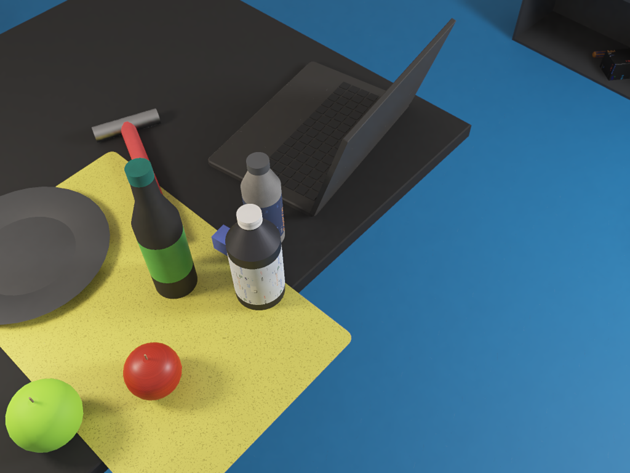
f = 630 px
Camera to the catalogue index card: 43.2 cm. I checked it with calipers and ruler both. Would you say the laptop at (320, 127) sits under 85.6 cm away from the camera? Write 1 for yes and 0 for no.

0

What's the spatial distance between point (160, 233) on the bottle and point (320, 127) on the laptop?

40.1 cm

